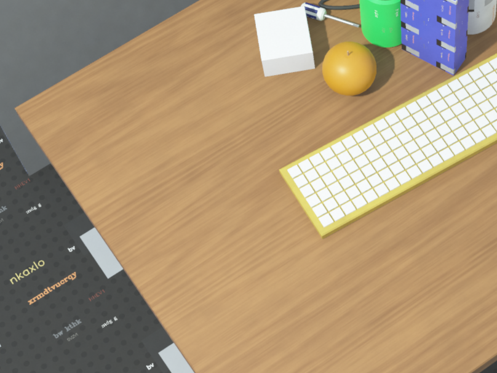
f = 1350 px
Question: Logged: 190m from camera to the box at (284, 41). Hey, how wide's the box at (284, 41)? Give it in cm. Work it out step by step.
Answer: 190m can't be right, so I'll go by the picture.
Depth ≈ 209.9 cm
Edge pixels: (259, 45), (309, 37)
Size in pixels = sqrt((309 - 259)^2 + (45 - 37)^2) = 51 px
Actual size = depth * size in pixels / focal length = 209.9 * 51 / 1350 = 7.9 cm
